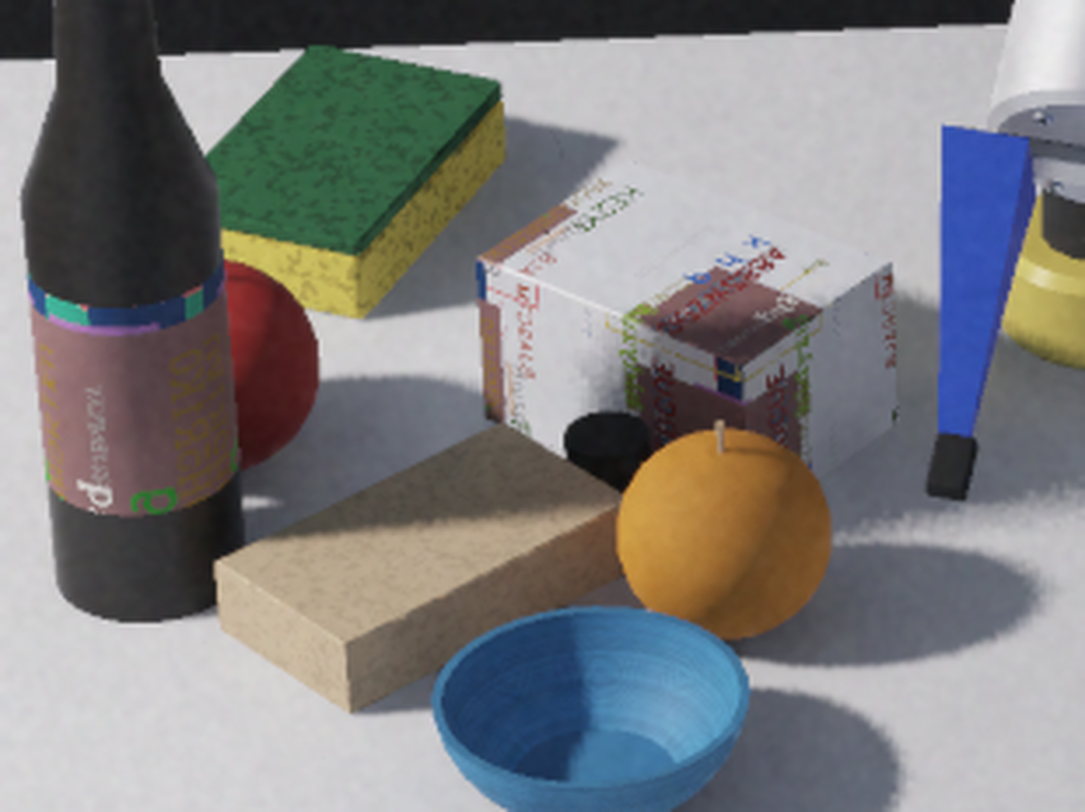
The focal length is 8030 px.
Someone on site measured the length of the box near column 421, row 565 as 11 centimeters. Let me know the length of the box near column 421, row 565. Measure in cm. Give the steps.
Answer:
True size ≈ 11.0 cm (from the question)
Answer: 11.0 cm
